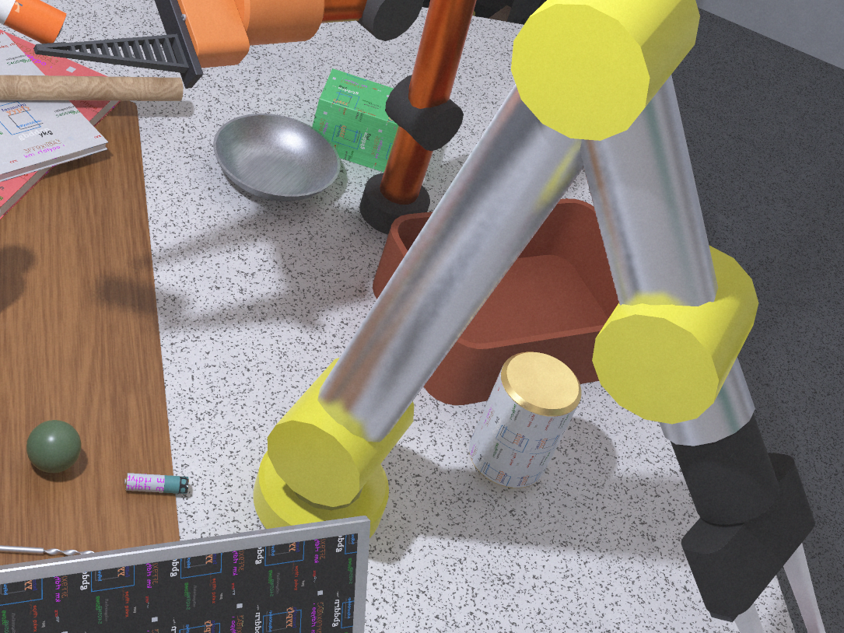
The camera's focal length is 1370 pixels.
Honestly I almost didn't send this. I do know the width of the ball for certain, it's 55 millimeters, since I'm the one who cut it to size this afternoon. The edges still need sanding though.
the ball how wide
55 millimeters wide.
